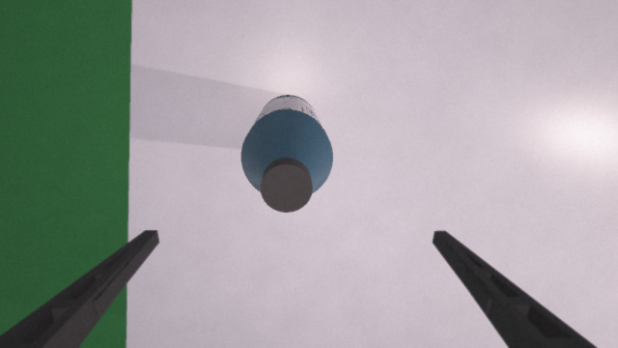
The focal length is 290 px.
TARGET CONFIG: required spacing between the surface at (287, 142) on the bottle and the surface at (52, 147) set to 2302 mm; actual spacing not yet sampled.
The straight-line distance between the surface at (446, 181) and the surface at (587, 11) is 233 mm.
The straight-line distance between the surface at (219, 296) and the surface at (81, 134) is 1090 mm.
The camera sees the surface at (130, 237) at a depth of 383 mm.
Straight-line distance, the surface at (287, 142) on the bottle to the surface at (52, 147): 1381 mm.
